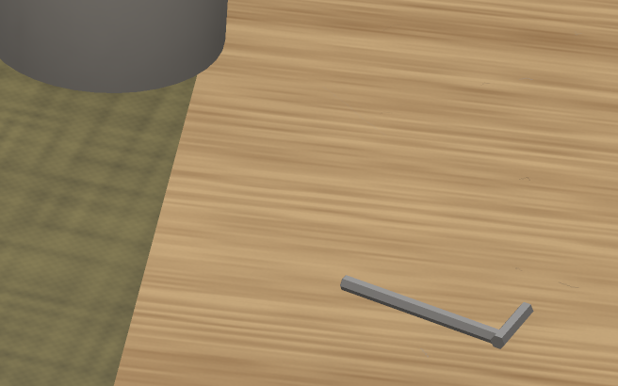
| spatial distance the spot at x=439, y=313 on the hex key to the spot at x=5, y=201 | 0.122 meters |
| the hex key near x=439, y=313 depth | 0.739 meters |
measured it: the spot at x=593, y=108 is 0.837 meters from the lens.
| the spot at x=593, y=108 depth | 0.837 meters |
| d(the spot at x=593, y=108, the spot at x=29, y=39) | 0.161 meters |
